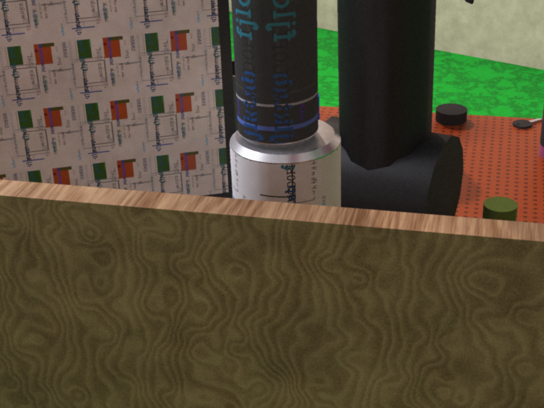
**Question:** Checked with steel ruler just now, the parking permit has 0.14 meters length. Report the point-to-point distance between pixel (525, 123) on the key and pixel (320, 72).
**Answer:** Approximately 2.54 meters

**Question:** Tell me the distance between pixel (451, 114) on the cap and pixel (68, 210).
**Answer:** Approximately 0.814 meters

